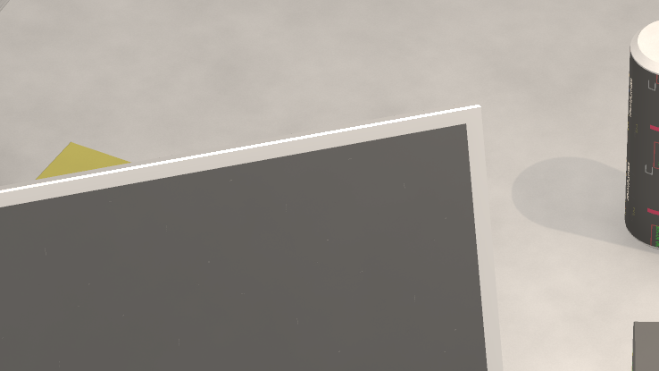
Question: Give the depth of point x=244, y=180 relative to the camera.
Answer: about 267 cm

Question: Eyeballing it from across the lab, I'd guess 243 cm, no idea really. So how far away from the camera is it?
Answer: about 267 cm

